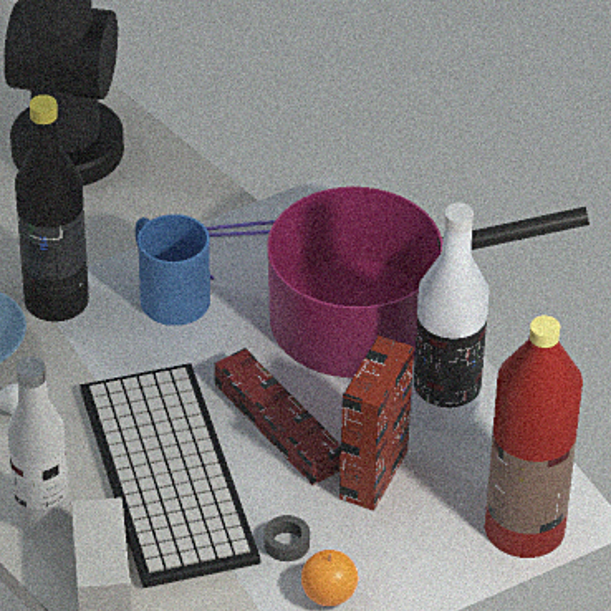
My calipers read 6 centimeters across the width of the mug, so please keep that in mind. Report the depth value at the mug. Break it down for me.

True size: about 6.0 cm (as stated)
Edge pixels: (140, 272), (209, 266)
Size in the image = sqrt((209 - 140)^2 + (272 - 266)^2) = 69 px
Focal length: about 2960 px
Distance from the camera = focal length * true size / size in the image = 2960 * 6.0 / 69 = 257.4 cm
